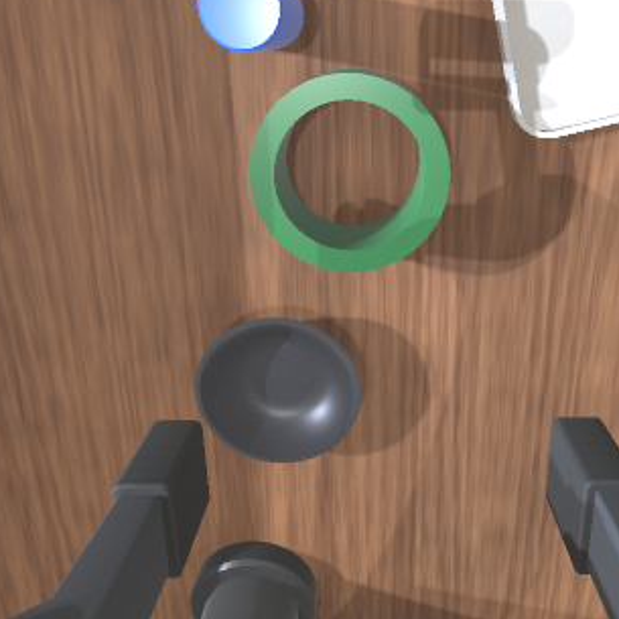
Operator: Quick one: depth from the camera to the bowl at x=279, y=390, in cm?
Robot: 42.3 centimeters
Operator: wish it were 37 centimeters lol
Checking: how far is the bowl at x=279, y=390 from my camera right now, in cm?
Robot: 42.3 centimeters
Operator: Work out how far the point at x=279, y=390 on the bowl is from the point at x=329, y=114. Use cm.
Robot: 17.6 centimeters
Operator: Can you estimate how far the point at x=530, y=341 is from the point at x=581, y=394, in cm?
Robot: 5.3 centimeters
